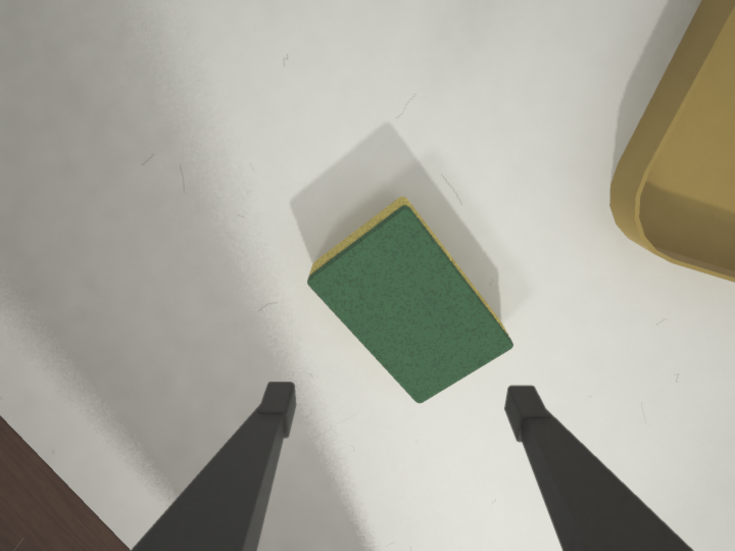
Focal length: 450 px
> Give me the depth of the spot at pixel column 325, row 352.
27.4 cm.
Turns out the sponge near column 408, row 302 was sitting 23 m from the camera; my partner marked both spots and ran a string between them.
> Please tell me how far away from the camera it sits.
23 m can't be right. It looks like about 23.2 cm.
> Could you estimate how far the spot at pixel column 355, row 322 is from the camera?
23.7 cm.
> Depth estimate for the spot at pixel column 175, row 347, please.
27.4 cm.
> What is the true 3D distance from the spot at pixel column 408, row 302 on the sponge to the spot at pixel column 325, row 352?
7.2 cm.
